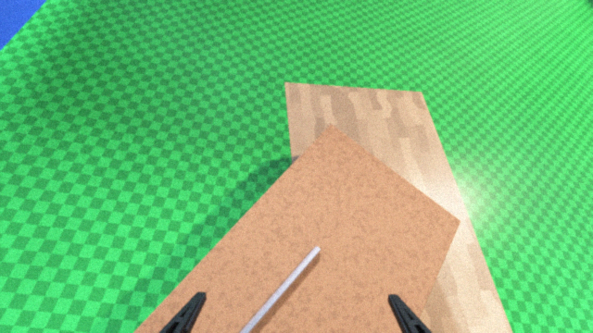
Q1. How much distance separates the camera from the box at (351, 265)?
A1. Approximately 20.1 cm

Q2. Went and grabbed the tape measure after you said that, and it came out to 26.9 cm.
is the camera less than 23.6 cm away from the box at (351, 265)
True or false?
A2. False

